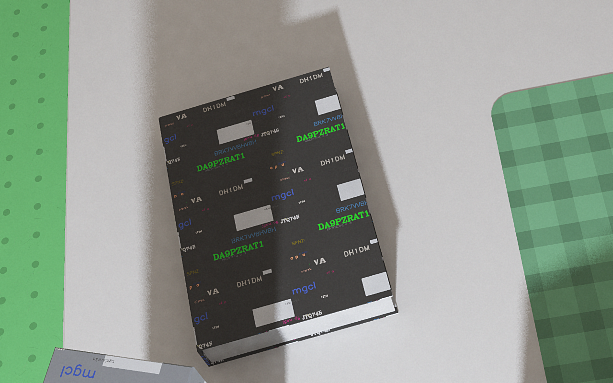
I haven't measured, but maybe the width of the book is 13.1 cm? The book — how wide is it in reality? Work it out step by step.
Distance ≈ 74.8 cm
Opposite edges: (179, 241), (364, 190)
Span in pixels = sqrt((364 - 179)^2 + (241 - 190)^2) = 192 px
Focal length ≈ 1130 px
Actual span = distance * span in pixels / focal length = 74.8 * 192 / 1130 = 12.7 cm
